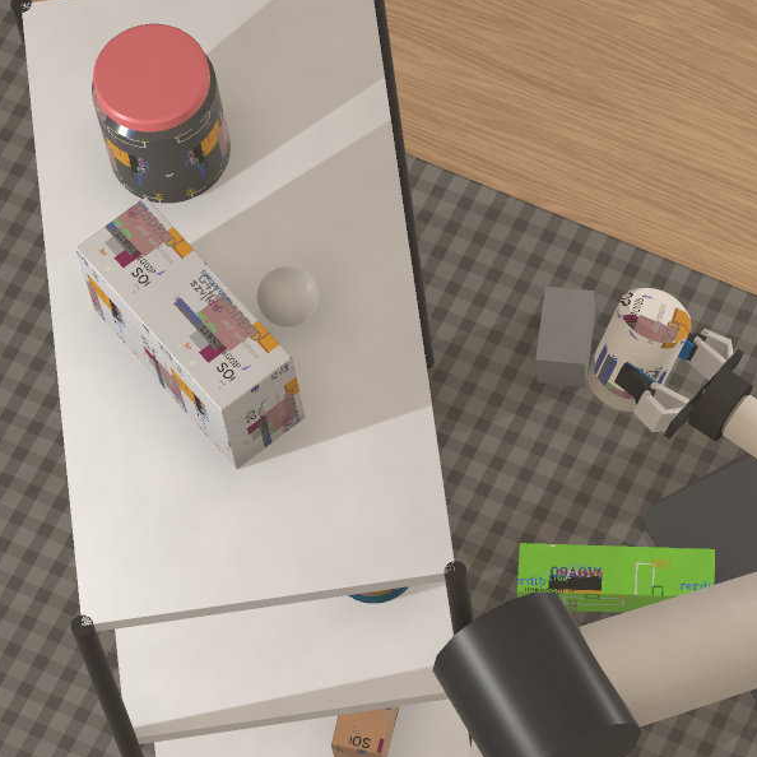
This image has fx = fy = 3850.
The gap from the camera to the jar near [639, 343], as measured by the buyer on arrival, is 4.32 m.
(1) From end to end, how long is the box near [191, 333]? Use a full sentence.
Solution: The true length of the box near [191, 333], not its pixel size, is 0.25 m.
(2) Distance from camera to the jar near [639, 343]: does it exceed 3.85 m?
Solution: yes
